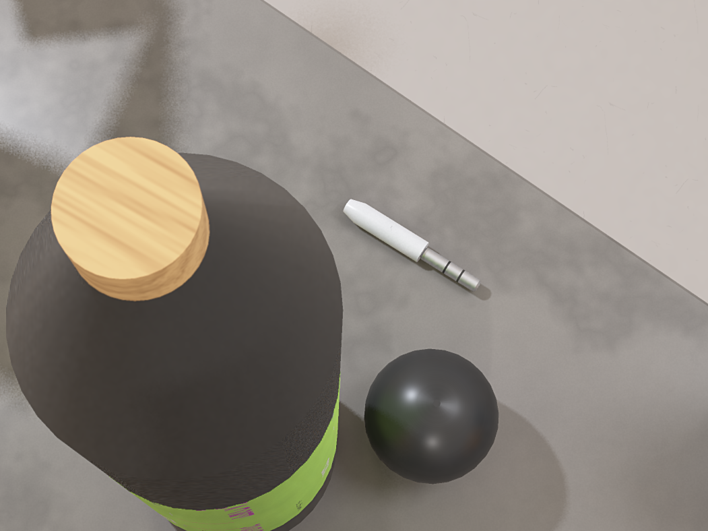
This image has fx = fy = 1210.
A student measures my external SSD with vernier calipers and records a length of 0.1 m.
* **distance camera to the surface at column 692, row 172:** 1.342 m
